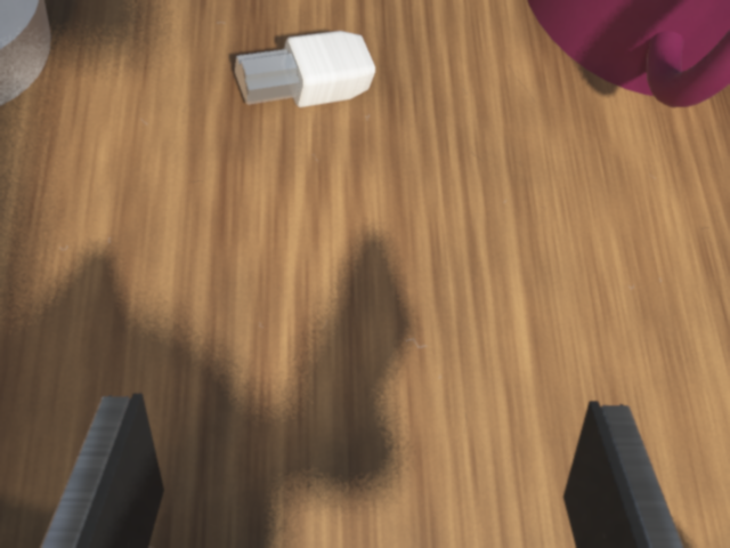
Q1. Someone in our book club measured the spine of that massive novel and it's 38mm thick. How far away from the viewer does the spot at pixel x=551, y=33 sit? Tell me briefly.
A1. Maybe 249mm.

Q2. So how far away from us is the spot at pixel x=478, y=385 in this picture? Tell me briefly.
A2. Its depth is about 192mm.

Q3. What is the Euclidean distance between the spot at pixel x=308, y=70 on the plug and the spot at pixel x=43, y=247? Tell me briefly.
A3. 83mm

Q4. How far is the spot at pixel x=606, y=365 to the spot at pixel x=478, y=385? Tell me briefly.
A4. Looks like 39mm.

